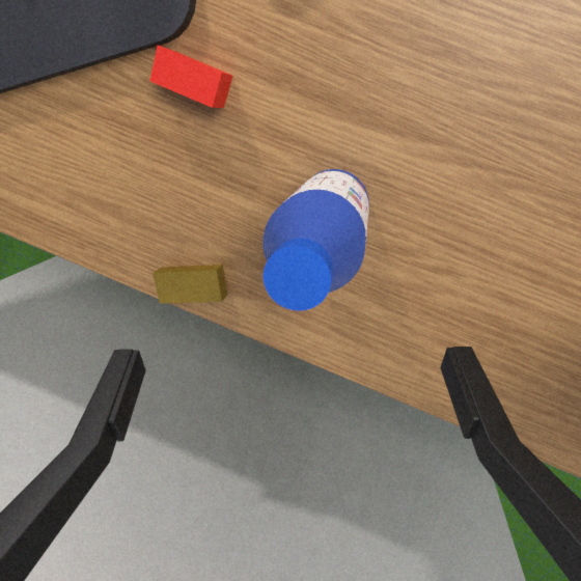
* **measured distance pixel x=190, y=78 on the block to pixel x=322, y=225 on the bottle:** 17.5 cm.
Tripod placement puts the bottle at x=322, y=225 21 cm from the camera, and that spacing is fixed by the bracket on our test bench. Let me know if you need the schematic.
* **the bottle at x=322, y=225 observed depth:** 21 cm.
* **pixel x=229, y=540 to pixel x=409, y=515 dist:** 29.1 cm.
